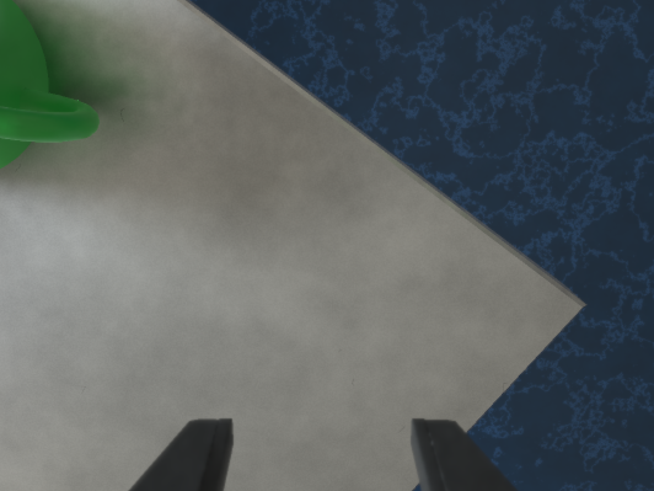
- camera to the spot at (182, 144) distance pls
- I'd estimate 27 centimetres.
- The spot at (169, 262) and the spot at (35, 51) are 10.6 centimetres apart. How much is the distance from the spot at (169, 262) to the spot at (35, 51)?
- 10.6 centimetres
